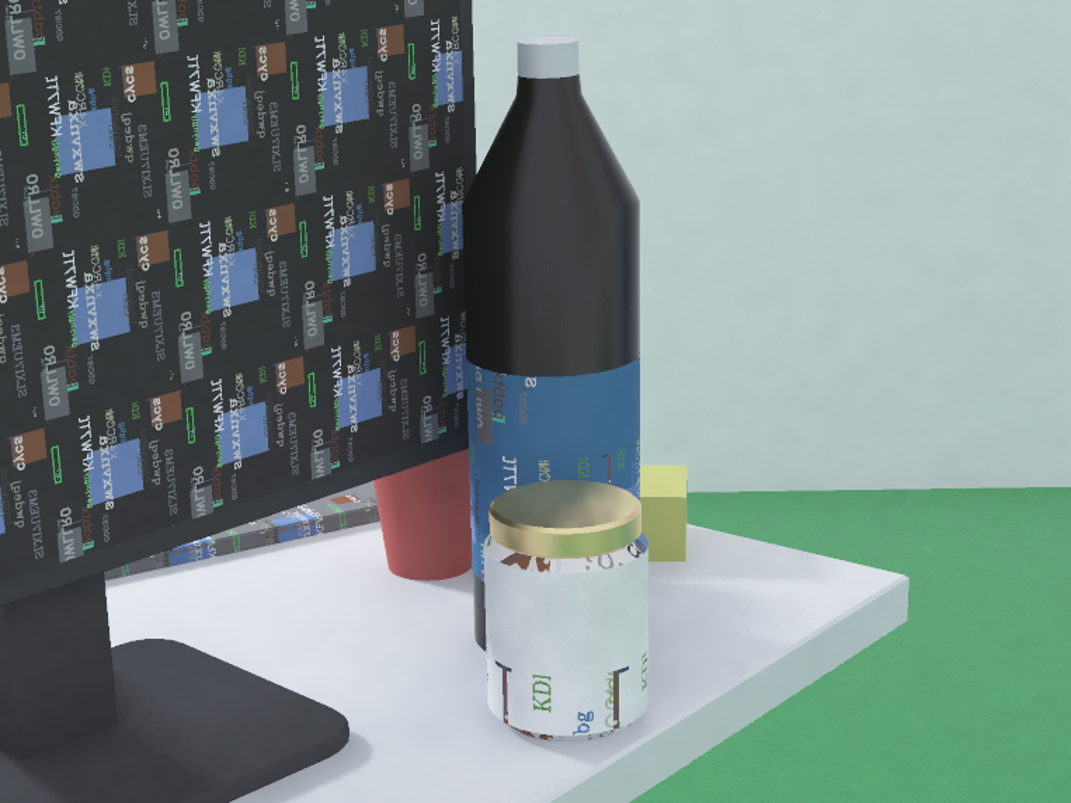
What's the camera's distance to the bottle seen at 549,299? roughly 98.6 centimeters
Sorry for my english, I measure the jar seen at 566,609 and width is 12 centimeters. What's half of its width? 6 centimeters
